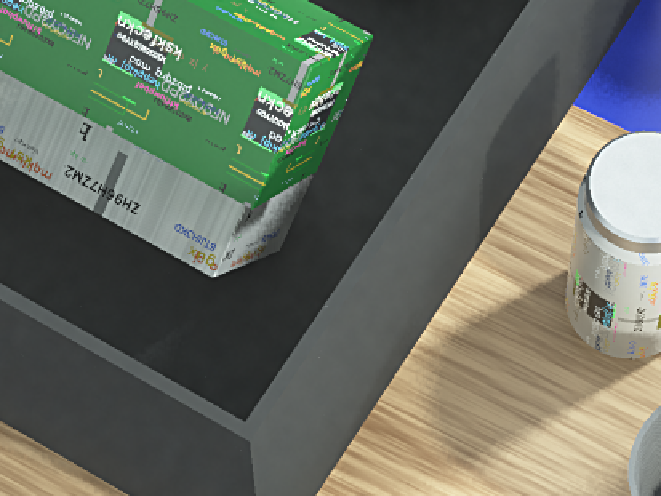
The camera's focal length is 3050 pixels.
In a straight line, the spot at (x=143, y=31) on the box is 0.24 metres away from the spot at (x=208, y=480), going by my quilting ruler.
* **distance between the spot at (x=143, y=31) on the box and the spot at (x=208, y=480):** 0.24 metres
